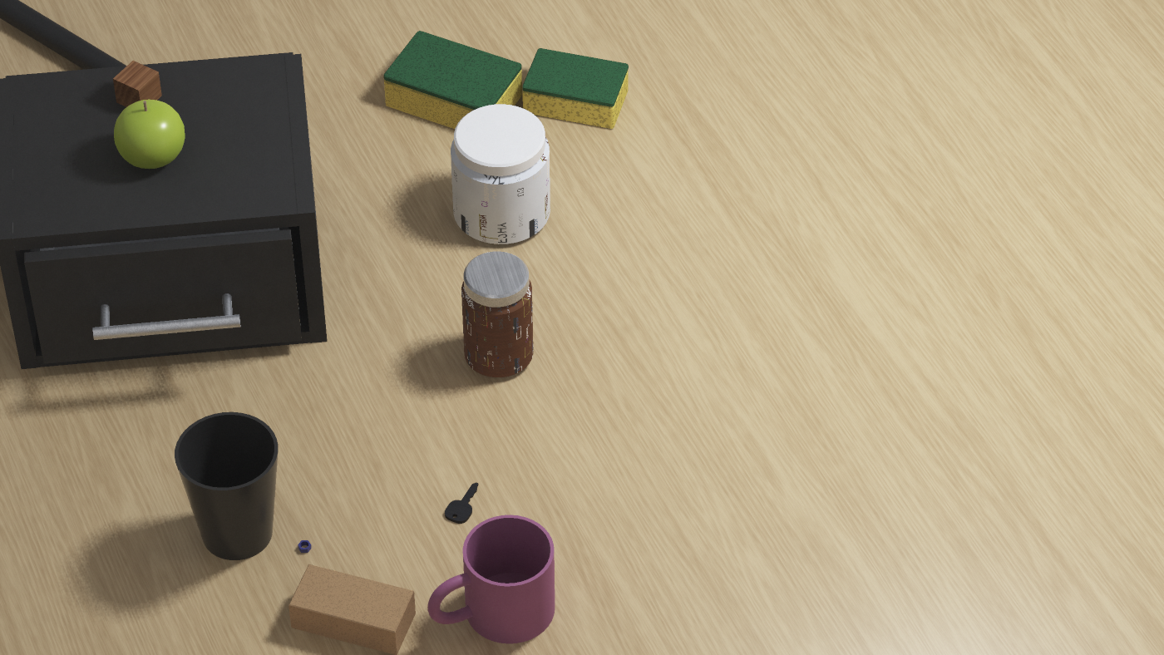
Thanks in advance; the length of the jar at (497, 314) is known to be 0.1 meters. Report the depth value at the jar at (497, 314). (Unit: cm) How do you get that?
Actual size = 10.0 cm (from the question)
Endpoints: (495, 251), (499, 376)
Apparent size = sqrt((499 - 495)^2 + (376 - 251)^2) = 125 px
Focal length ≈ 3060 px
Depth = focal length * actual size / apparent size = 3060 * 10.0 / 125 = 244.8 cm
